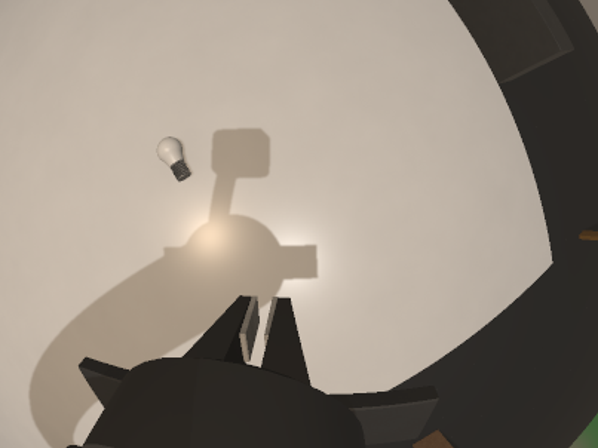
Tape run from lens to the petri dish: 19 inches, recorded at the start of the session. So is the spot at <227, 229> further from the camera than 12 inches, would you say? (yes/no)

No.

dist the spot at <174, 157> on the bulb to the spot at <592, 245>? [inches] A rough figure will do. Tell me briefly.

About 108 inches, straight-line.

